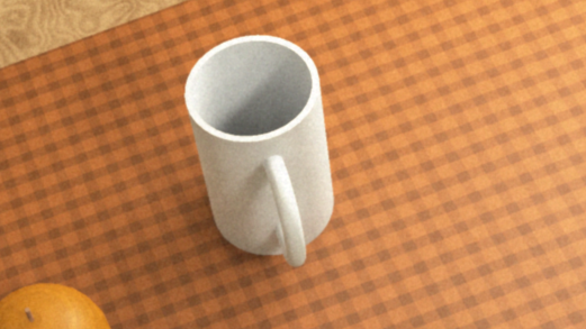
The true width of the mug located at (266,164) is 0.06 metres.
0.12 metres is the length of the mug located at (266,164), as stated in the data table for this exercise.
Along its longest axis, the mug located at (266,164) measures 0.12 metres.
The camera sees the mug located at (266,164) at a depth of 0.76 metres.
